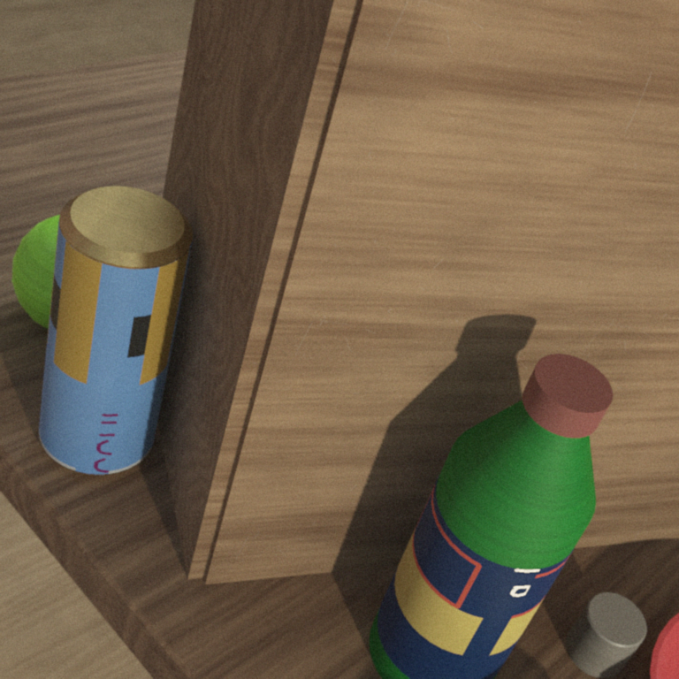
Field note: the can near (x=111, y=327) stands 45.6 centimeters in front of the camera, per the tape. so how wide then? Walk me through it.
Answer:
Depth ≈ 45.6 cm (as stated)
Endpoints: (48, 325), (173, 337)
Size in the image = √((173 - 48)² + (337 - 325)²) = 126 px
Focal length ≈ 1060 px
True size = depth × size in the image / focal length = 45.6 × 126 / 1060 = 5.4 cm
